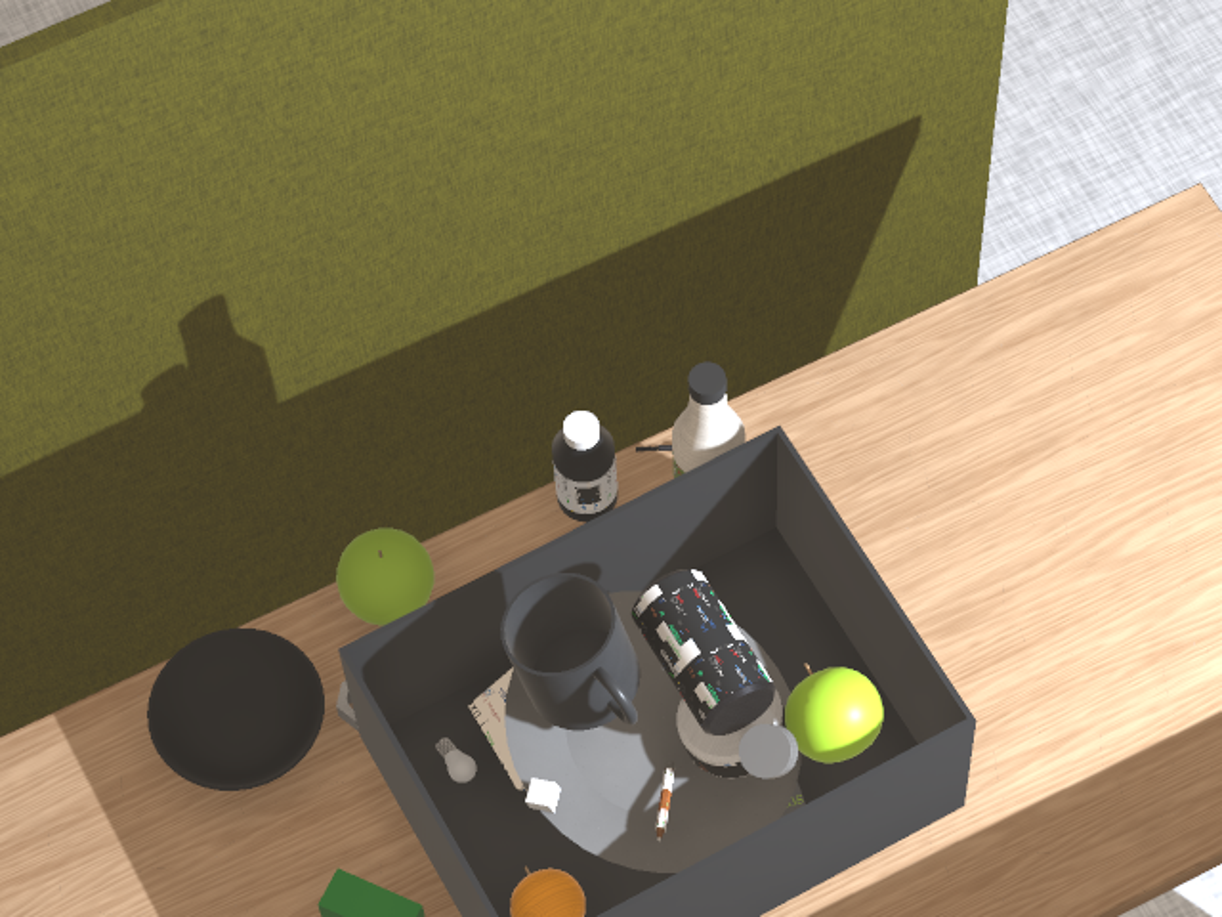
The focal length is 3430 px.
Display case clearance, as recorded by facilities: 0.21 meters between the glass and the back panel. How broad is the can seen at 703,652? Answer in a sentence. The true width of the can seen at 703,652 is 0.06 meters.
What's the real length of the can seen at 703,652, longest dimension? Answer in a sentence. The true length of the can seen at 703,652, not its pixel size, is 0.13 meters.
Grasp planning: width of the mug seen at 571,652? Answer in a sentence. The width of the mug seen at 571,652 is 0.09 meters.
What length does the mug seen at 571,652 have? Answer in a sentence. The overall length of the mug seen at 571,652 works out to 0.12 meters.
